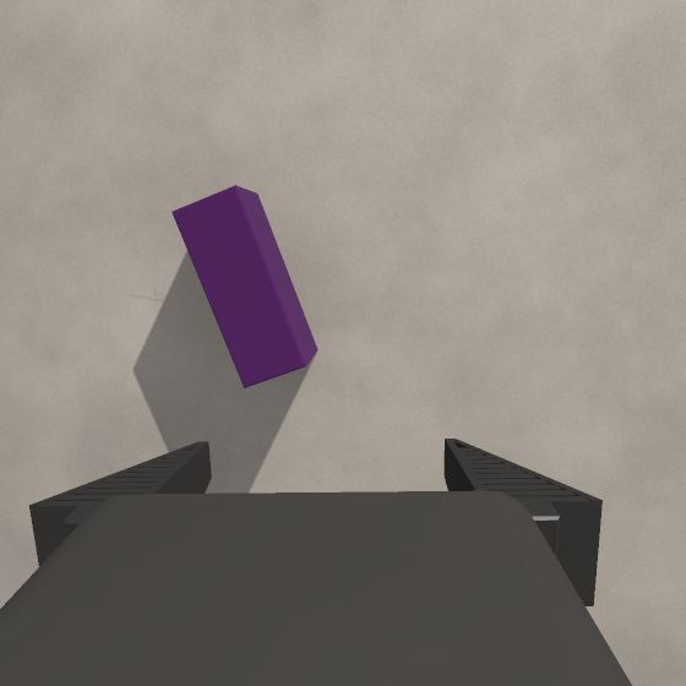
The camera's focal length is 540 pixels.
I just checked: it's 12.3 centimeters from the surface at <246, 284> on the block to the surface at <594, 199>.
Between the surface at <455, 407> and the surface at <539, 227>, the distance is 7.2 centimeters.
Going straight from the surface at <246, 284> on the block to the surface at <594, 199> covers 12.3 centimeters.
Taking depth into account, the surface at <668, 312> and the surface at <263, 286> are 14.2 centimeters apart.
